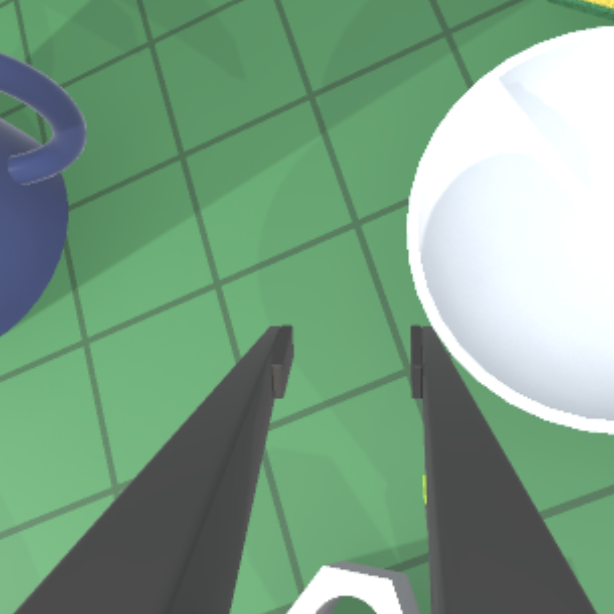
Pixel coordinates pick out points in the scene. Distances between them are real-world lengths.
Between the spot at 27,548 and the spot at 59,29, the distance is 19 cm.
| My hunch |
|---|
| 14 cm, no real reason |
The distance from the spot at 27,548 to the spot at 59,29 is 19 cm.
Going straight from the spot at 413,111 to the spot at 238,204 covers 7 cm.
